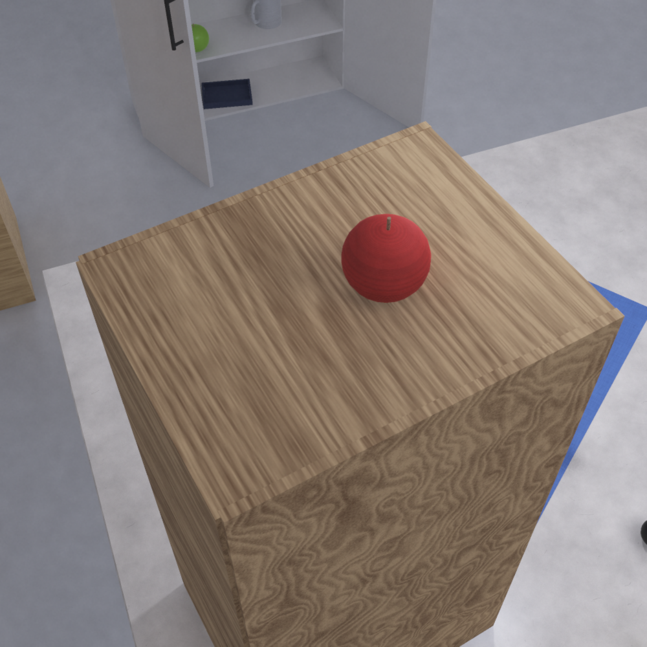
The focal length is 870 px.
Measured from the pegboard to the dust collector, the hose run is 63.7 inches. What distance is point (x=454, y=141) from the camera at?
108 inches.
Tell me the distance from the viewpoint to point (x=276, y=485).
20.4 inches.
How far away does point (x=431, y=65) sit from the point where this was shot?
117.8 inches.
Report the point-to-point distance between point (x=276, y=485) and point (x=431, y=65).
105.9 inches.
